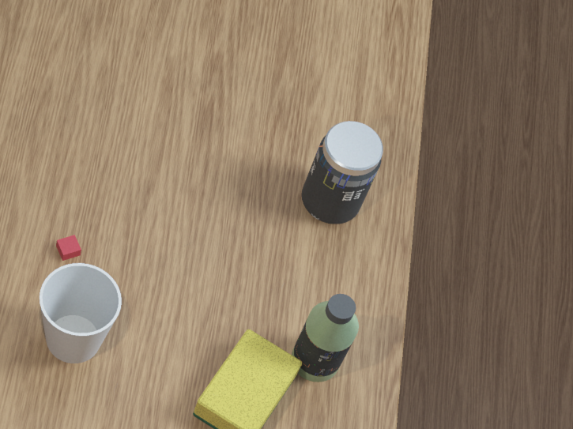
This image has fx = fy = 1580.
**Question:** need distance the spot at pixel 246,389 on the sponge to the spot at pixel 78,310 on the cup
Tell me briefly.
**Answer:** ~0.21 m

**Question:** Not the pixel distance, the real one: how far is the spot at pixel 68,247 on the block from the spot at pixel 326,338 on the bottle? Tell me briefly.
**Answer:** I get 0.32 m.

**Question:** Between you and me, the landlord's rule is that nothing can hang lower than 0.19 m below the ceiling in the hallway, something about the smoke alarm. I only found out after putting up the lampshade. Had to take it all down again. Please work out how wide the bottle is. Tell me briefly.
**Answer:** 0.05 m, roughly.

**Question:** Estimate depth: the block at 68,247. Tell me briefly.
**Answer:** The depth is 1.8 m.

